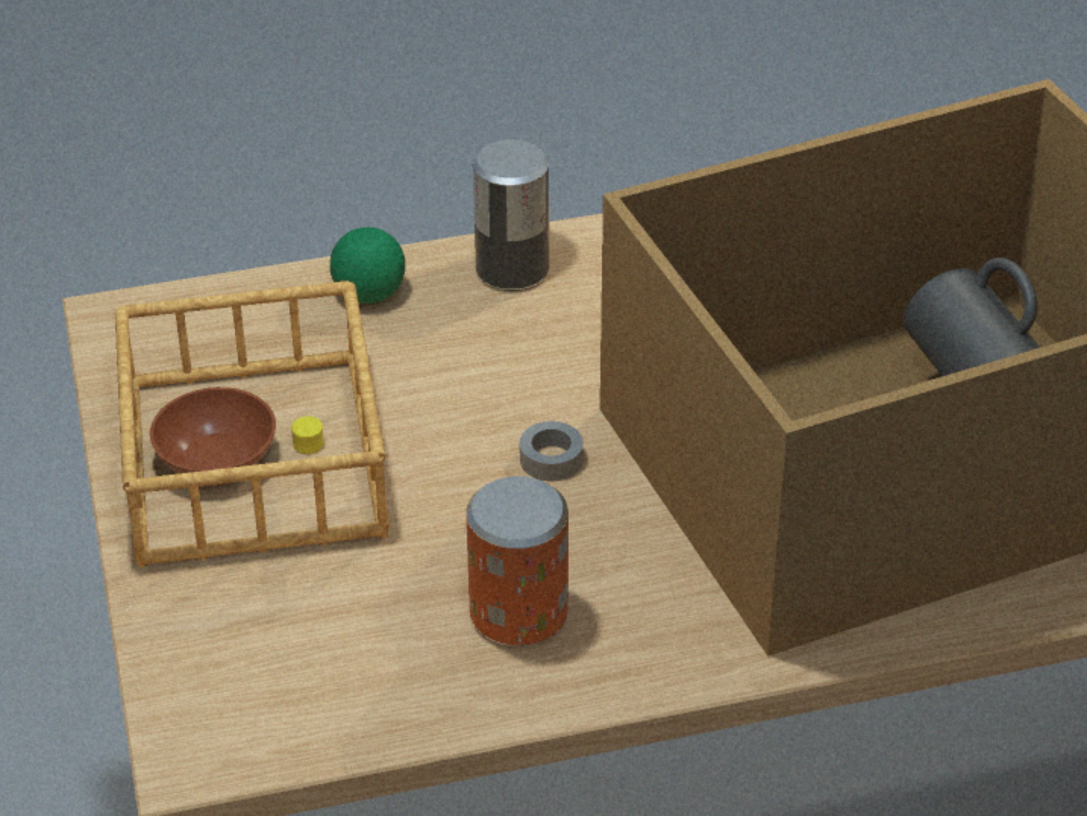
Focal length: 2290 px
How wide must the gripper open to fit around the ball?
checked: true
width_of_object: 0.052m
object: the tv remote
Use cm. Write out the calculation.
Depth ≈ 198.4 cm
Edge pixels: (340, 240), (398, 287)
Size in the image = √((398 - 340)² + (287 - 240)²) = 75 px
Physical size = depth · size in the image / focal length = 198.4 · 75 / 2290 = 6.5 cm
